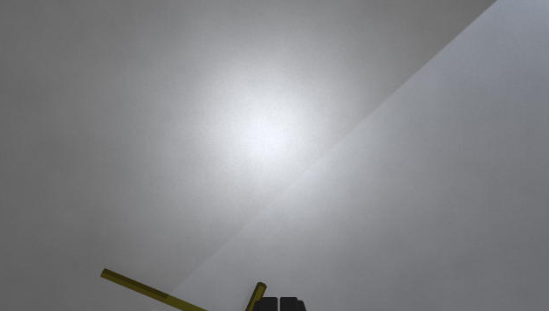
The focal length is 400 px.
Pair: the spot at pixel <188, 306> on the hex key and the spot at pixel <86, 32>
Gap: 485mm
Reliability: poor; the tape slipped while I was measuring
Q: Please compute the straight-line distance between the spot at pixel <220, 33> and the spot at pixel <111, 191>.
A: 79mm
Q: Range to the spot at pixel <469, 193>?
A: 163mm
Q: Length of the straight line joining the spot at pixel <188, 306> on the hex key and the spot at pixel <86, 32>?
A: 120mm
